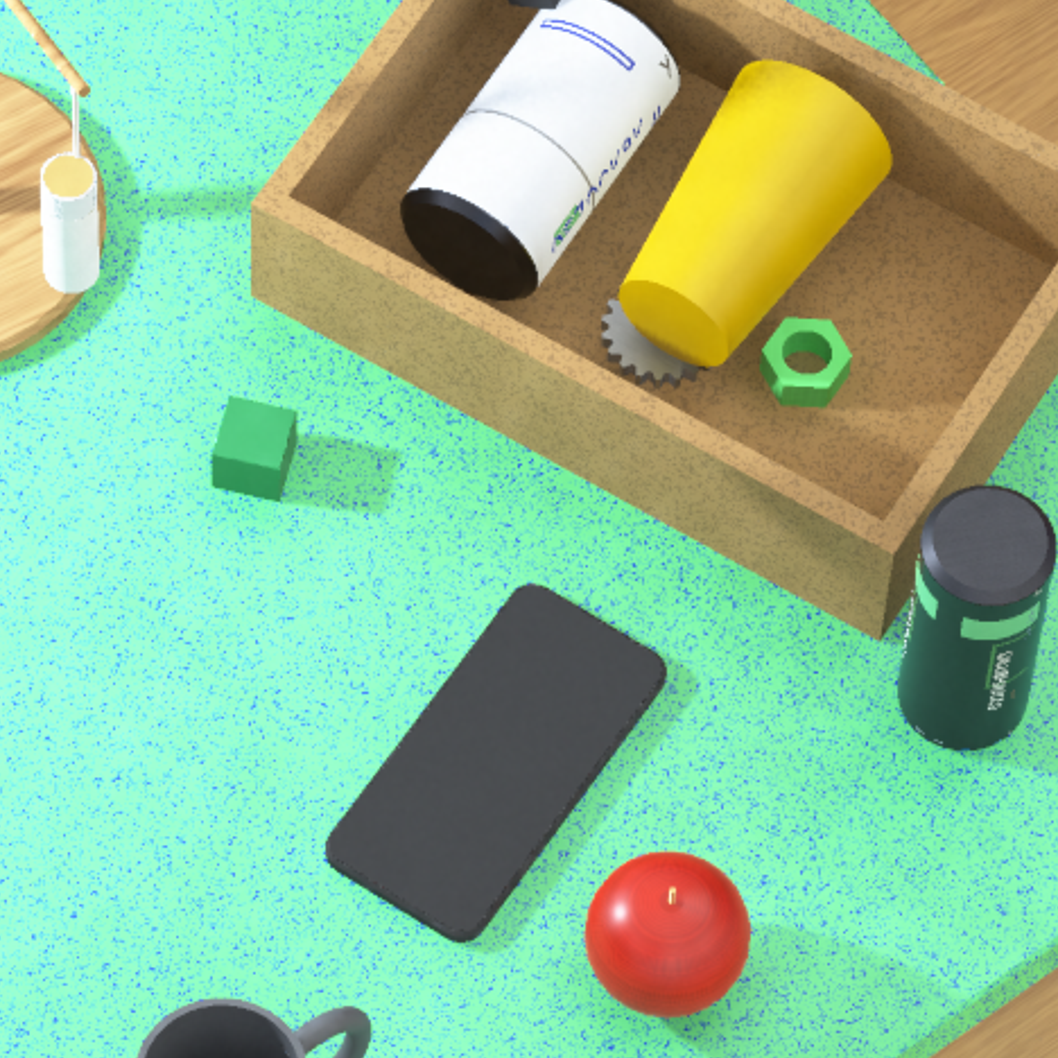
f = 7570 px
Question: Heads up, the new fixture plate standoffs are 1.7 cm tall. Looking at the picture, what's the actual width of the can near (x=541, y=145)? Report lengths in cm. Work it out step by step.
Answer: Distance from the camera ~ 310.0 cm
Edges: (476, 97), (605, 192)
Size in pixels = sqrt((605 - 476)**2 + (192 - 97)**2) = 160 px
Actual size = distance from the camera * size in pixels / focal length = 310.0 * 160 / 7570 = 6.6 cm
